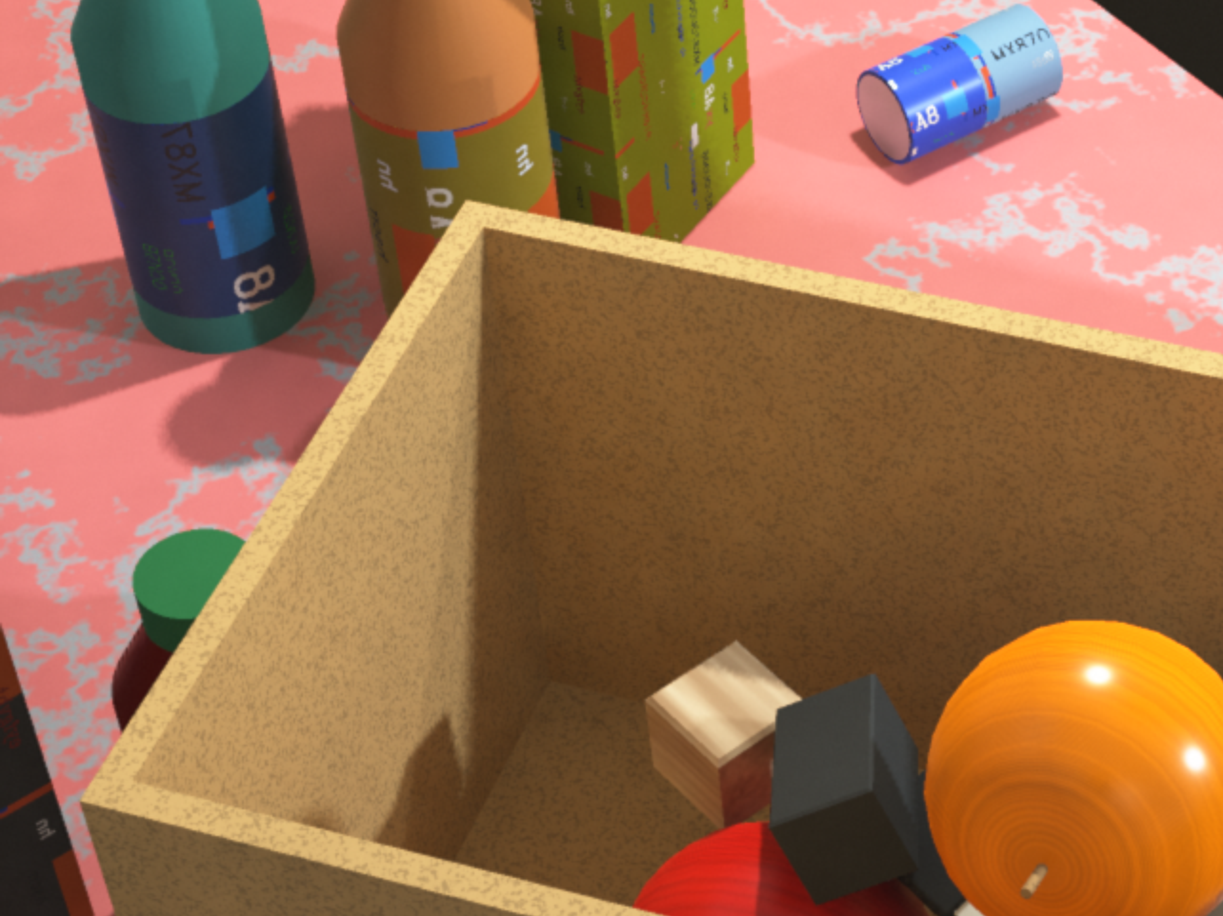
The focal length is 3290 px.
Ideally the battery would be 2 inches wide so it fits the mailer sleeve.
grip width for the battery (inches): 1.2
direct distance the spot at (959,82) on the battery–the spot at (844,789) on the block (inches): 15
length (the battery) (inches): 2.7
